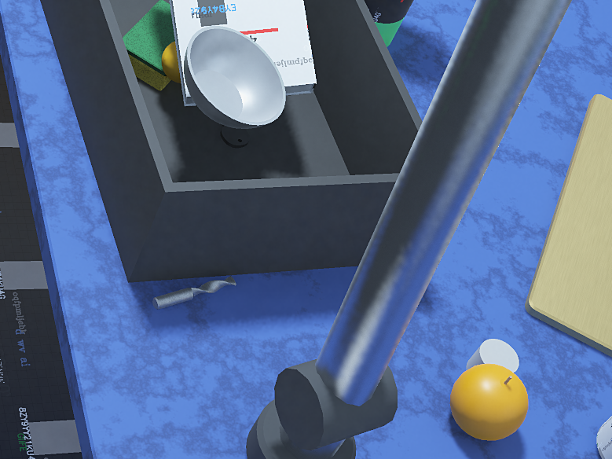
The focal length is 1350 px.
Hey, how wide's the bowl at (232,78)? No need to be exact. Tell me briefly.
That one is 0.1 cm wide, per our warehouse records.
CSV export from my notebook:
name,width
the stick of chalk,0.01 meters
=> About 0.1 meters, going by the photo. Is 0.1 cm a typo?
